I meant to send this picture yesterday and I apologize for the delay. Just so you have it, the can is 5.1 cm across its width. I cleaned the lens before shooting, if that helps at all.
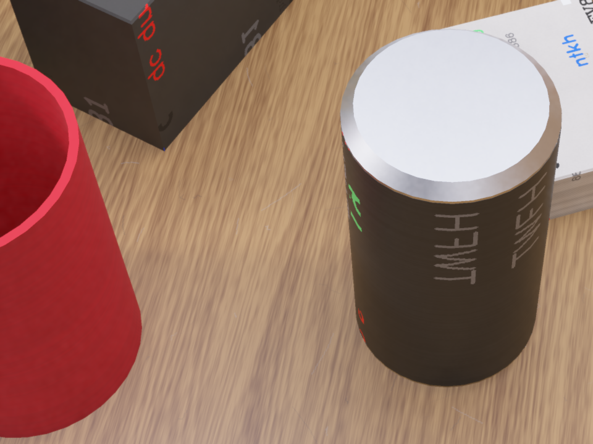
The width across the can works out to 5.1 cm.
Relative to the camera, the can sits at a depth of 31.1 cm.
